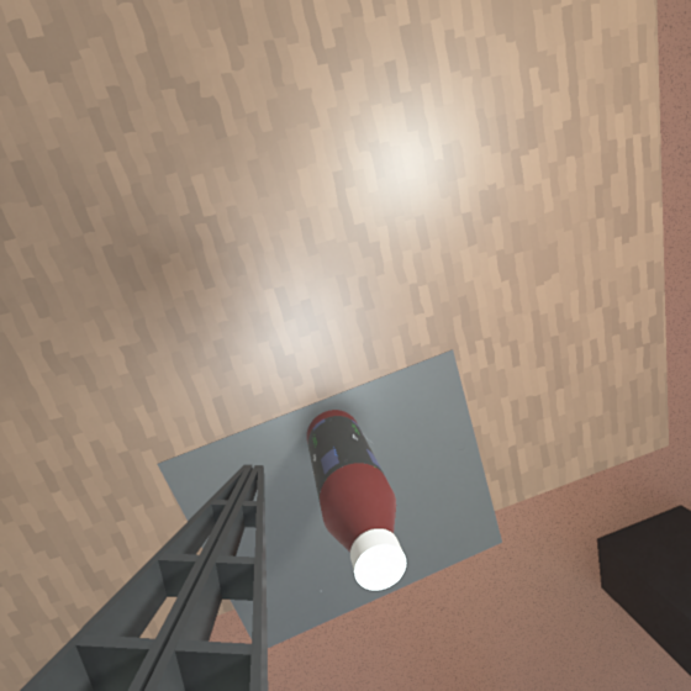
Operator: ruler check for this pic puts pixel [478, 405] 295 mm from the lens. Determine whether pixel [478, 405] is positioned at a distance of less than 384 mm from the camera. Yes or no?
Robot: yes
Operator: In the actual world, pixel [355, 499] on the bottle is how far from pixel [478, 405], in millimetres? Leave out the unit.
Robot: 152
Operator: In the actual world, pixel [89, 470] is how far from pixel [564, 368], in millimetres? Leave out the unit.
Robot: 349
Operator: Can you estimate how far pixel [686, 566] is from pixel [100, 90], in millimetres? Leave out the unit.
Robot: 1291
